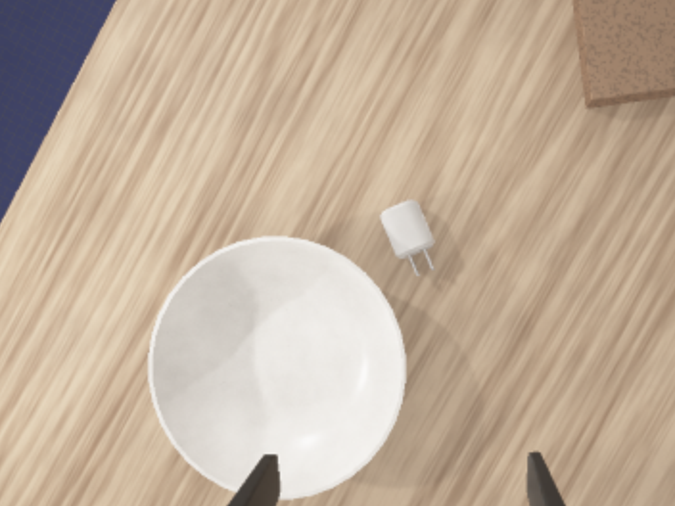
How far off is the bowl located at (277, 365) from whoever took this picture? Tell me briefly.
Estimated at 42 cm.
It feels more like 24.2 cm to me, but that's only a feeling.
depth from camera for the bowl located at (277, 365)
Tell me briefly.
About 42 cm.
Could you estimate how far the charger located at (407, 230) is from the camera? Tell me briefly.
37.3 cm or so.
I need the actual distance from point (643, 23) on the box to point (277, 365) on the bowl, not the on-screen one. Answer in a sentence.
I'd say 39.1 cm.
